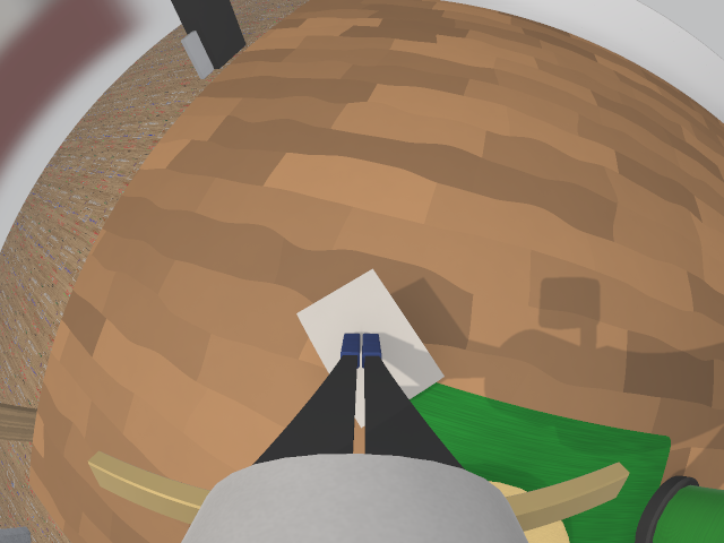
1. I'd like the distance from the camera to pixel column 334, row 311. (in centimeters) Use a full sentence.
The range from the camera to pixel column 334, row 311 is 17.3 cm.
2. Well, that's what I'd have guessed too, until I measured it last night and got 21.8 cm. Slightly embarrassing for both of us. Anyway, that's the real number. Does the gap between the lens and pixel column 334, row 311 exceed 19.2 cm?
yes
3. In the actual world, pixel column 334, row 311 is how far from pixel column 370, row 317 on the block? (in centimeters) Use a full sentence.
Pixel column 370, row 317 on the block and pixel column 334, row 311 are 2.6 cm apart.
